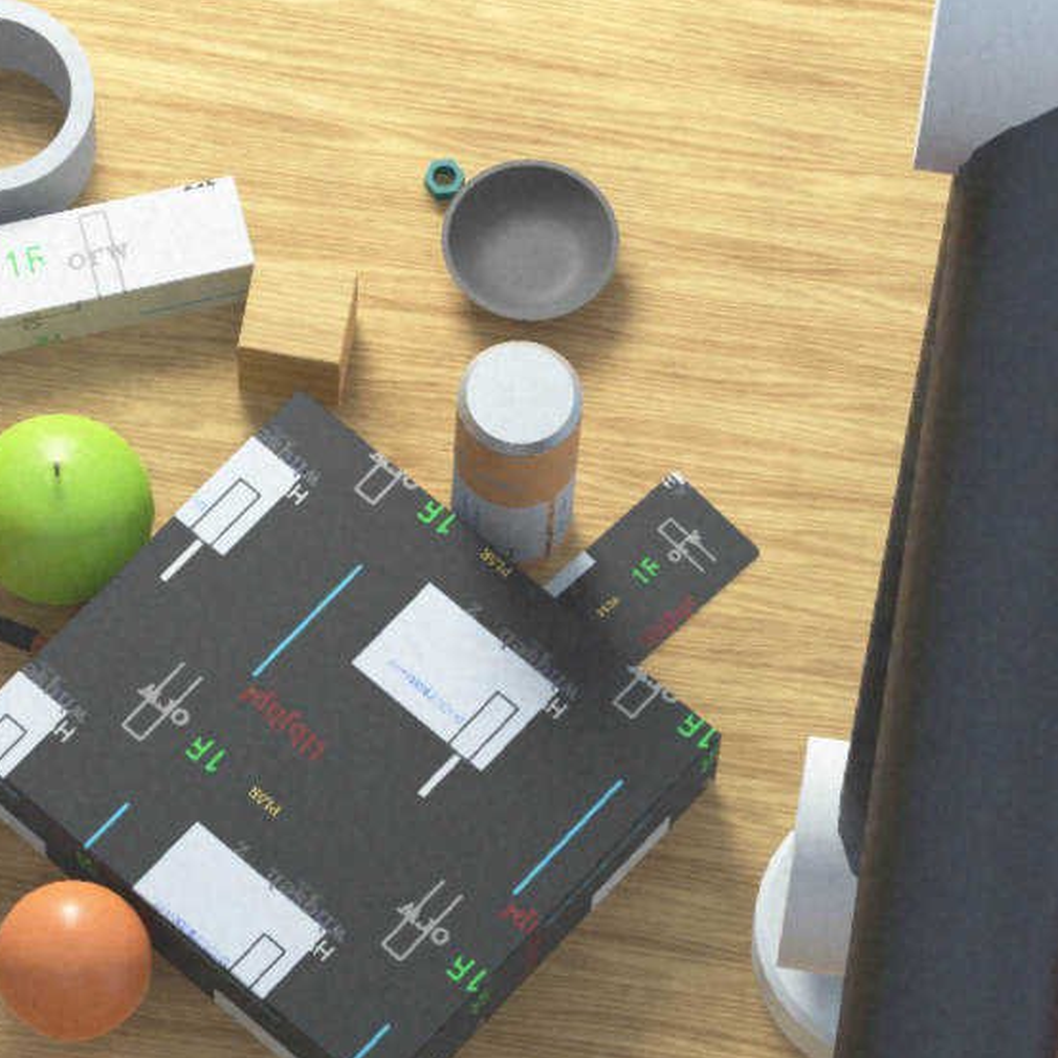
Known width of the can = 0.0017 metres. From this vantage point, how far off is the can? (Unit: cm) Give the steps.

0.0017 metres can't be right, so I'll go by the picture.
Physical size ≈ 5.2 cm
Edges: (453, 449), (577, 461)
Size in pixels = √((577 - 453)² + (461 - 449)²) = 125 px
Focal length ≈ 7570 px
Distance from the camera = focal length · physical size / size in pixels = 7570 · 5.2 / 125 = 314.9 cm
